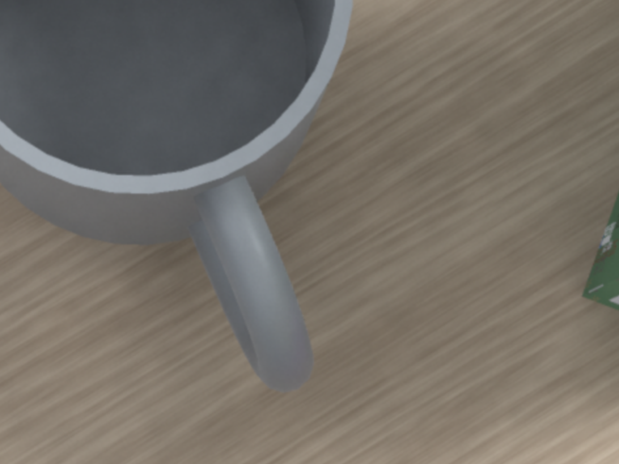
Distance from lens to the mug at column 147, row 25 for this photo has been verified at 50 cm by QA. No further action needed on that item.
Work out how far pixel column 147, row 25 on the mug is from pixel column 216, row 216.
It comes to 8.1 cm.
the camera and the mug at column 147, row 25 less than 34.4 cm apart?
No
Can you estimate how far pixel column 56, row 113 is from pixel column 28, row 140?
0.8 cm
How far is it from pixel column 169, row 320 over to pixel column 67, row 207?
4.9 cm
